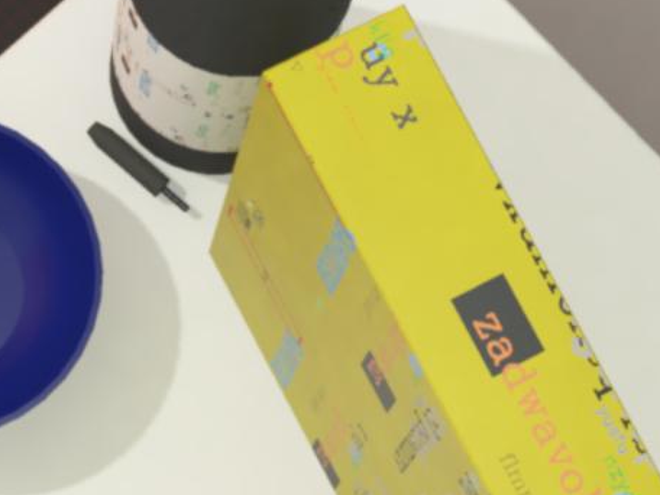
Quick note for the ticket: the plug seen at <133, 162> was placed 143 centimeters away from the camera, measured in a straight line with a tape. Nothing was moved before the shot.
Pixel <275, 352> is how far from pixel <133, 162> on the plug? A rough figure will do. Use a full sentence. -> The 3D distance between pixel <133, 162> on the plug and pixel <275, 352> comes to 10 centimeters.
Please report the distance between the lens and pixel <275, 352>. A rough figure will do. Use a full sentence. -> In camera coordinates, pixel <275, 352> has a depth of 139 centimeters.
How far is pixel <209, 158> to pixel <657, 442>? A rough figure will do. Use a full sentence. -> The distance from pixel <209, 158> to pixel <657, 442> is 22 centimeters.
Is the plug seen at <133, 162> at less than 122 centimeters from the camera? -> no
